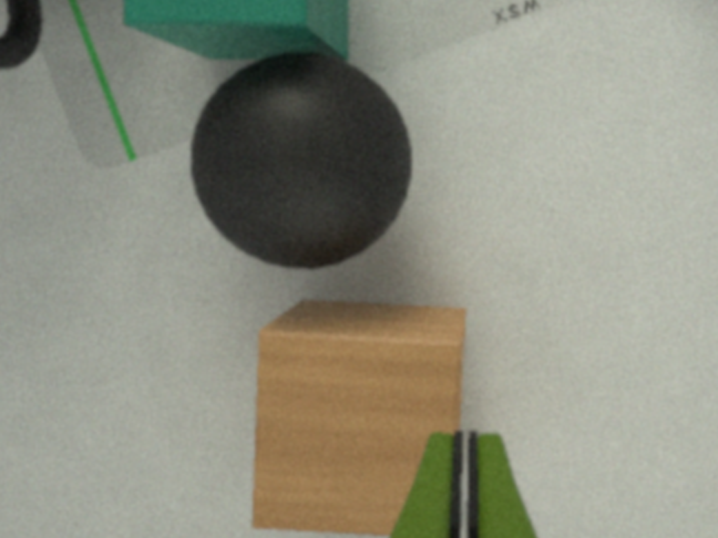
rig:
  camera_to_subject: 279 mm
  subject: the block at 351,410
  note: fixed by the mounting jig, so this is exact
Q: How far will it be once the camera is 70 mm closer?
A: 209 mm.
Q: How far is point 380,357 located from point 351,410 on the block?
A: 21 mm.
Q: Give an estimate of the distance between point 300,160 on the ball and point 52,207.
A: 148 mm.
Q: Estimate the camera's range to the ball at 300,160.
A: 261 mm.
